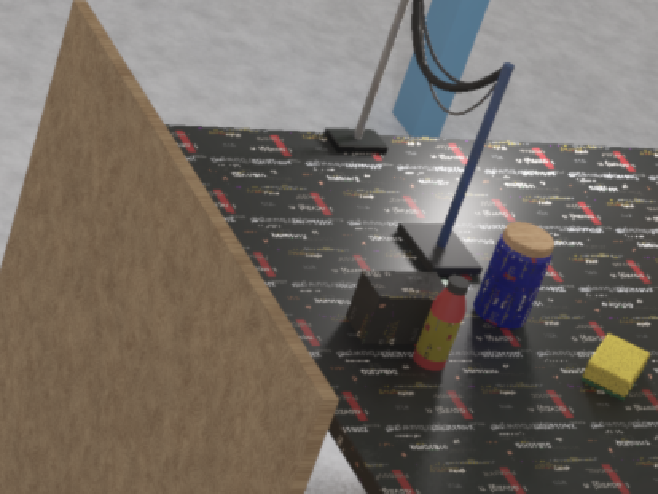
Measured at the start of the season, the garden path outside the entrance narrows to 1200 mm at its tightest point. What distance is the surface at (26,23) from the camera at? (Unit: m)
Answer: 5.2 m.
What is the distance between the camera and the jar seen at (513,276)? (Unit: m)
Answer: 3.37 m.
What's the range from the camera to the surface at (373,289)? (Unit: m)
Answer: 3.25 m.
